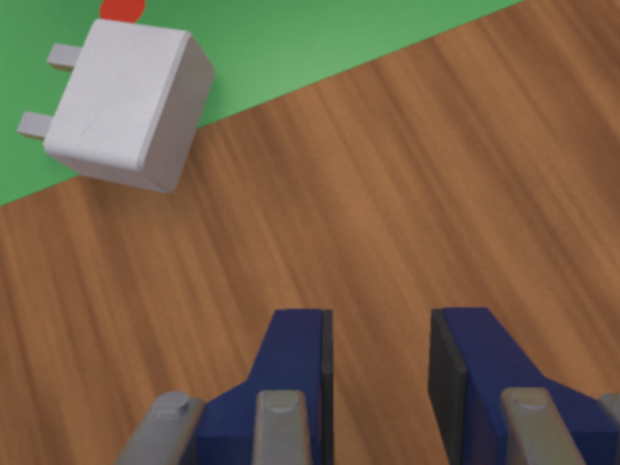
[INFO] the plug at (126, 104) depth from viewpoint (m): 0.142
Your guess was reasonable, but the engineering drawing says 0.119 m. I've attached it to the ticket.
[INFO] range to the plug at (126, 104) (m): 0.119
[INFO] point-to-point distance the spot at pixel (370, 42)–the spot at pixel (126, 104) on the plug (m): 0.057
